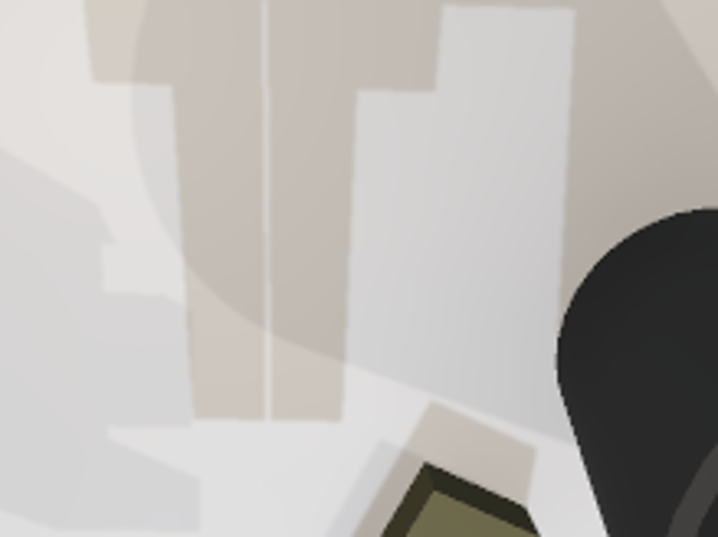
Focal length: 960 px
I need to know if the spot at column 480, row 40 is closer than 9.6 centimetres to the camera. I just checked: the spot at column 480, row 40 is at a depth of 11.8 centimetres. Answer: nope
